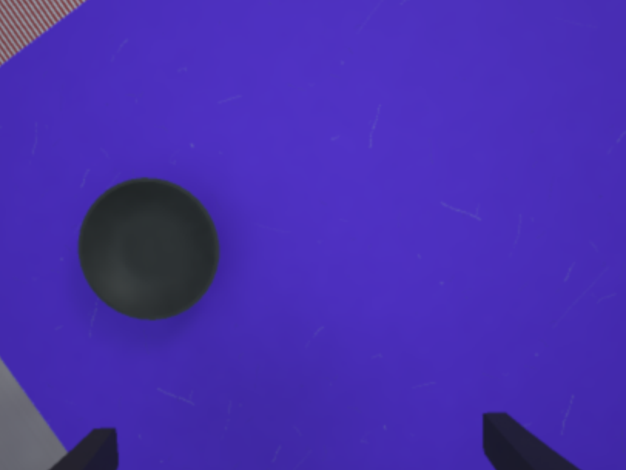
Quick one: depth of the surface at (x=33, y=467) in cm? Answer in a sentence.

The camera is separated from the surface at (x=33, y=467) by 74.7 cm.

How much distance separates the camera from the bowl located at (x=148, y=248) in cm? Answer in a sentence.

Along the camera's viewing axis, the bowl located at (x=148, y=248) is 35.5 cm out.

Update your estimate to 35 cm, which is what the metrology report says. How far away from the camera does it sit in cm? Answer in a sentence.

The z-distance from the camera to the bowl located at (x=148, y=248) is 35 cm.

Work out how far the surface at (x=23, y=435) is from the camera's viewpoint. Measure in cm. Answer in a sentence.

In camera coordinates, the surface at (x=23, y=435) has a depth of 75.3 cm.

